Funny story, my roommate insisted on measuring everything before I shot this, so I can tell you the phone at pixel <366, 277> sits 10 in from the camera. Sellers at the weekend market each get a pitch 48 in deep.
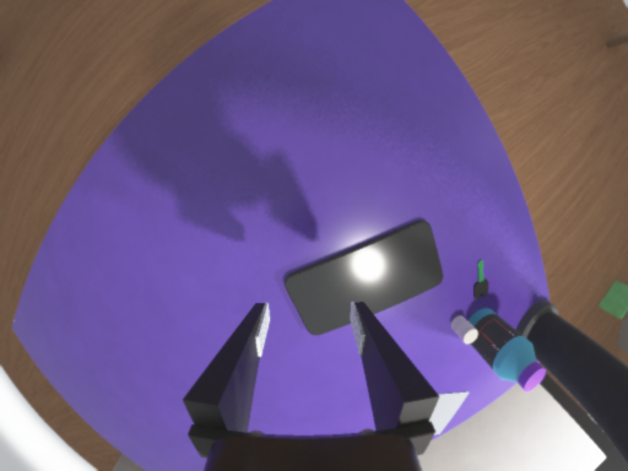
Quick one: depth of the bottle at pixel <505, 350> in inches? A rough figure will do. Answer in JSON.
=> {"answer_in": 8}
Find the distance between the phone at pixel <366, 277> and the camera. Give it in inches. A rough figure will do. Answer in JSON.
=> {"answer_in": 10}
